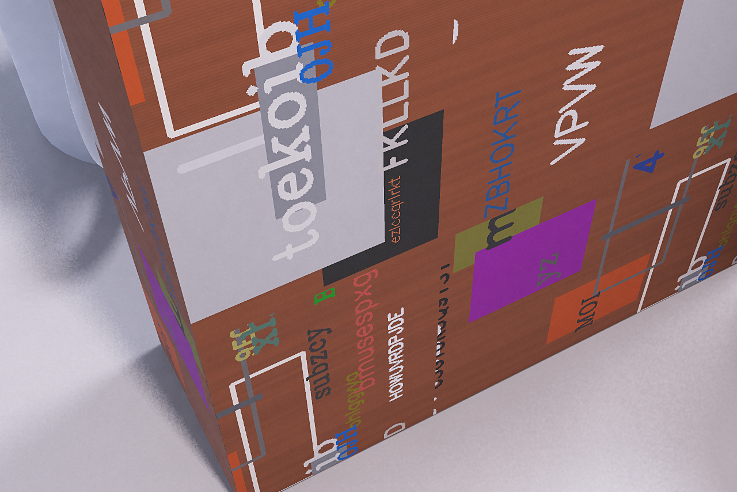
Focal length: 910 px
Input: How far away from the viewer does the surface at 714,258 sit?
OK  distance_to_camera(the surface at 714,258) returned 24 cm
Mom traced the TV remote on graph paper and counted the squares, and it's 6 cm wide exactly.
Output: 24 cm.
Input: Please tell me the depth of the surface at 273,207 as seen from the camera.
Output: Approx. 14.4 cm.
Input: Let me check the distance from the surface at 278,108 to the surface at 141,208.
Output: Approx. 3.6 cm.
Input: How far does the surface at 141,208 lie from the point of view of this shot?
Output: Approx. 15.4 cm.
